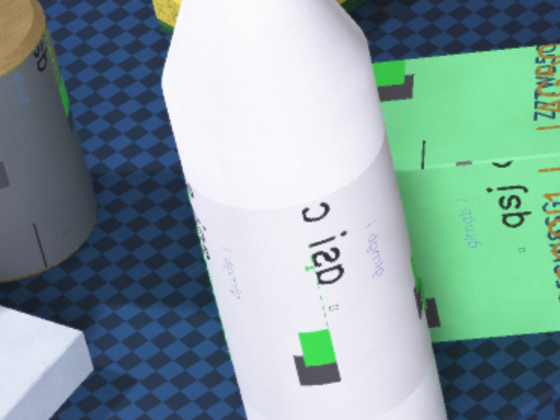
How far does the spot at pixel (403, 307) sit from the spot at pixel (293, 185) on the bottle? approximately 0.09 metres
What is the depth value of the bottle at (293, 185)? approximately 1.37 metres
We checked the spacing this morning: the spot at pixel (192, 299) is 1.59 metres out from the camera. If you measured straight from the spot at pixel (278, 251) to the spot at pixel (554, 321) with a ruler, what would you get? approximately 0.17 metres
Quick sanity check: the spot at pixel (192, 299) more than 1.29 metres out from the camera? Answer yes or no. yes
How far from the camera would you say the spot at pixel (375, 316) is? approximately 1.43 metres
